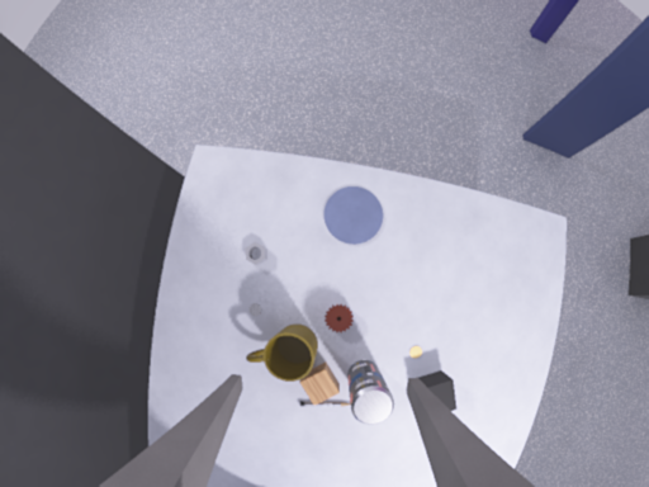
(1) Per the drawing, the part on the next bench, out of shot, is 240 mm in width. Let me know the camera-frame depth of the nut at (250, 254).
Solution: 459 mm
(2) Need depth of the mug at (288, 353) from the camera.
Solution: 440 mm
